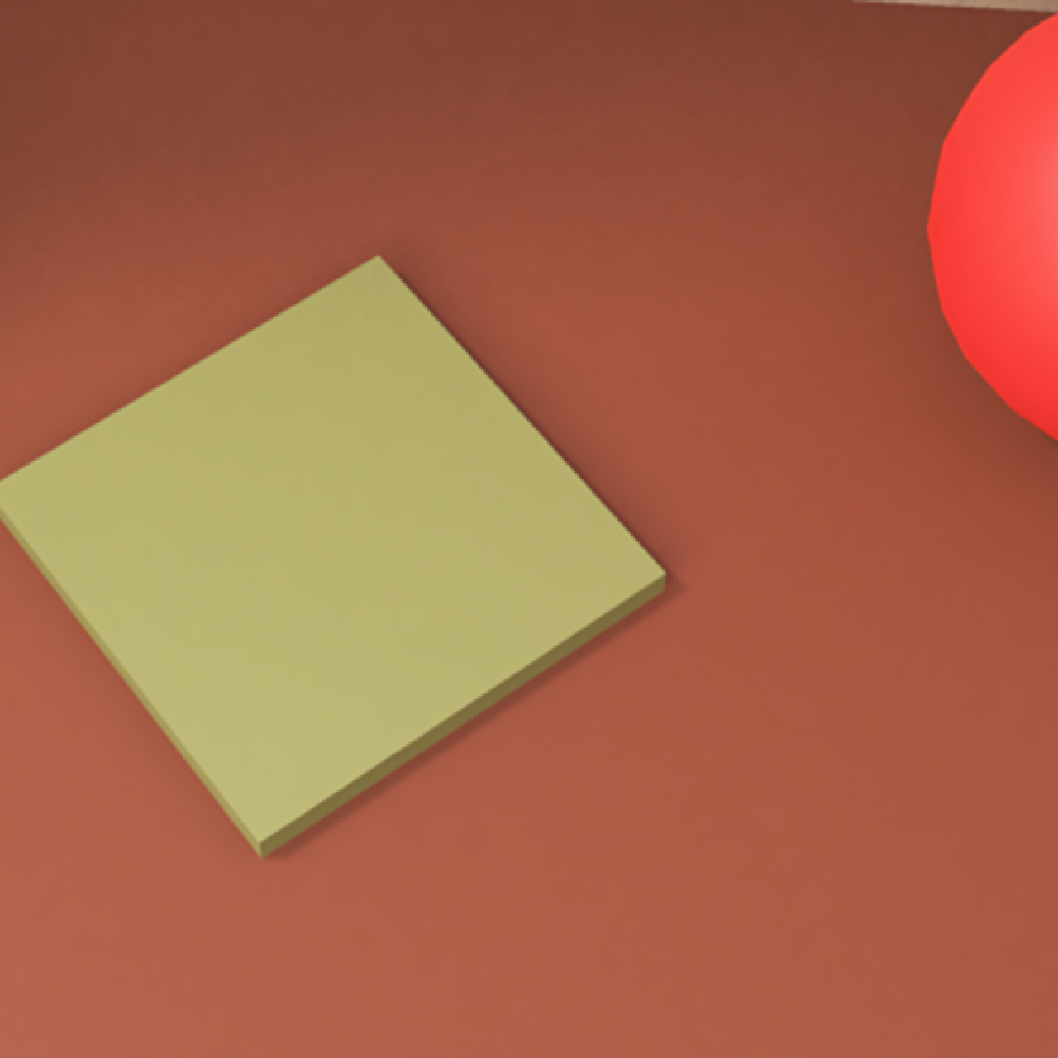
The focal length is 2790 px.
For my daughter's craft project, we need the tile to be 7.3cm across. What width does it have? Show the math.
Depth ≈ 44.4 cm
Edge pixels: (122, 675), (518, 411)
Size in pixels = √((518 - 122)² + (675 - 411)²) = 476 px
Real size = depth · size in pixels / focal length = 44.4 · 476 / 2790 = 7.6 cm
